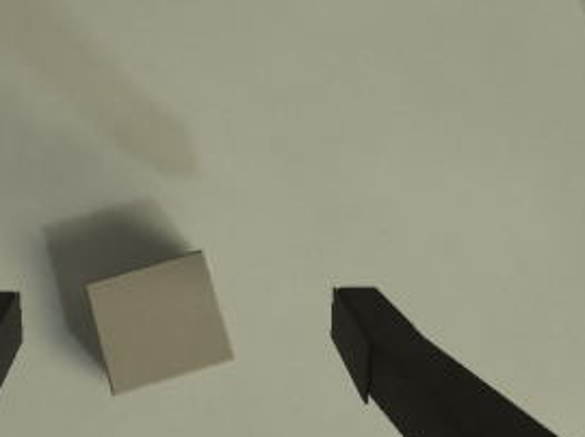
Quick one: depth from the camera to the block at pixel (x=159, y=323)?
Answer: ~16.8 cm
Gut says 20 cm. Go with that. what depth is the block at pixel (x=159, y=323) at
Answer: ~16.8 cm
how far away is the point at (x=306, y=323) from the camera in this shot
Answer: ~19.8 cm
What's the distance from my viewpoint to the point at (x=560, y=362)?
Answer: ~21.3 cm
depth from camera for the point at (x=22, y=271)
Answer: ~18 cm
